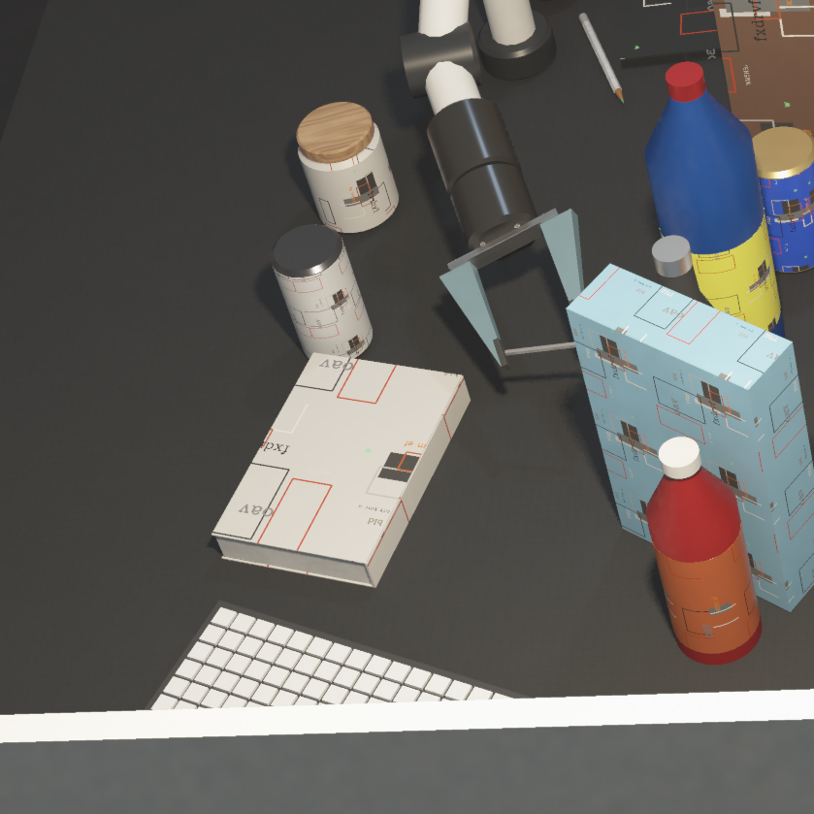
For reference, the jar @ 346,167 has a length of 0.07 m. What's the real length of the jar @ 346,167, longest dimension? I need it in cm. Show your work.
Physical size = 7.0 cm (given)
No estimate is needed, so the answer is 7.0 cm.
